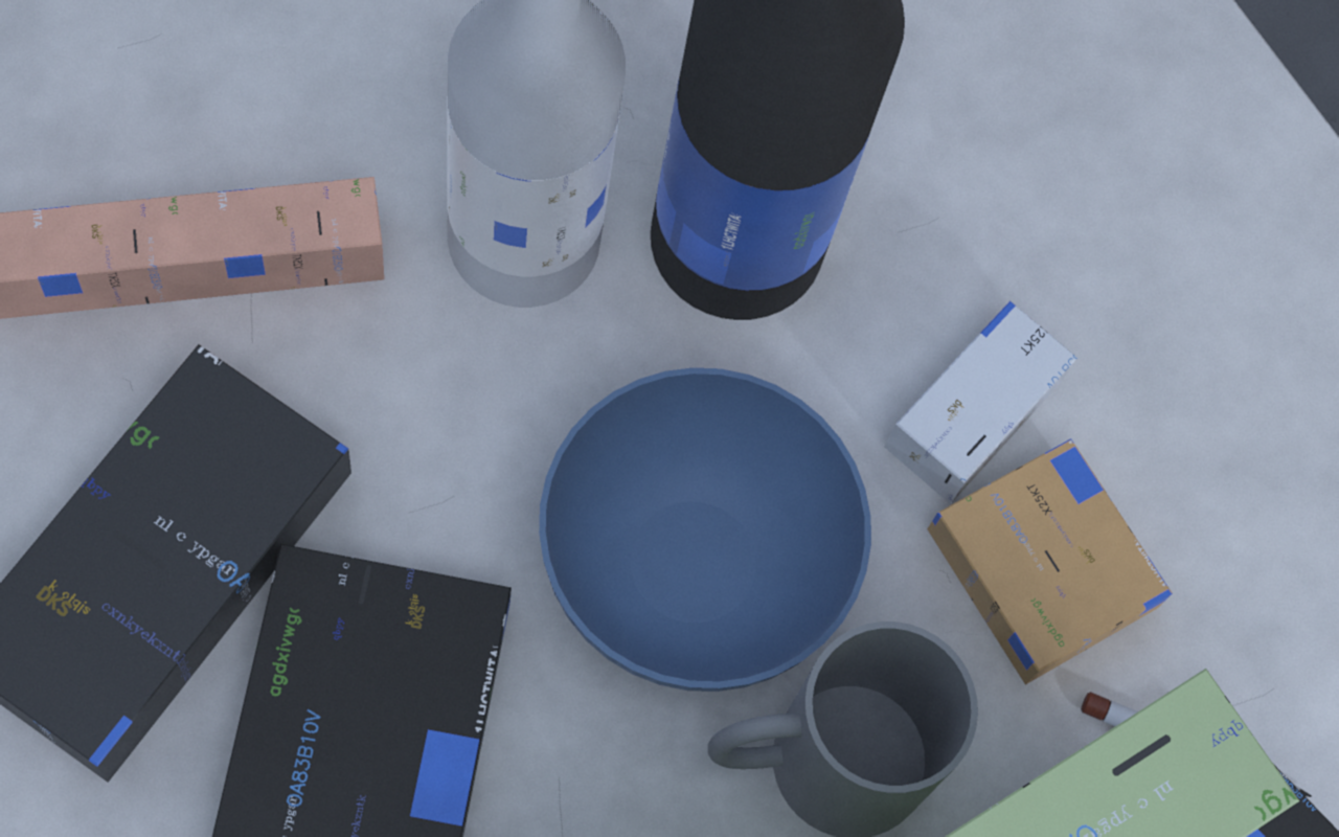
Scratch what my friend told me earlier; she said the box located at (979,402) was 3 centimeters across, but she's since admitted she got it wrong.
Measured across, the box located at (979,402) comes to 4 centimeters.
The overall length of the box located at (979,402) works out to 9 centimeters.
